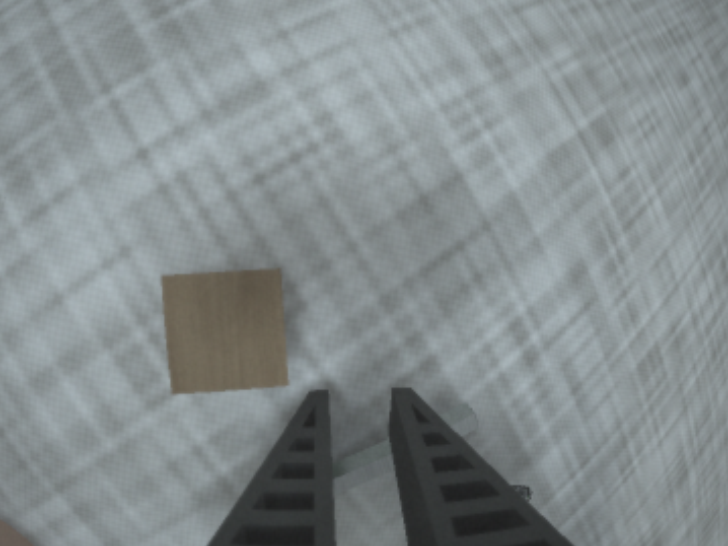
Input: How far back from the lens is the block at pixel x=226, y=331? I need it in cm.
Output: 8.6 cm
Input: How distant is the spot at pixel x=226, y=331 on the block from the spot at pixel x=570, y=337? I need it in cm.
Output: 11.4 cm
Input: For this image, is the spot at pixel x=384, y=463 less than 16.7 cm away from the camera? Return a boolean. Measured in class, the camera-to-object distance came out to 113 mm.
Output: true
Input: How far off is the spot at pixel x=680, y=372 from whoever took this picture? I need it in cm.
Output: 16.5 cm
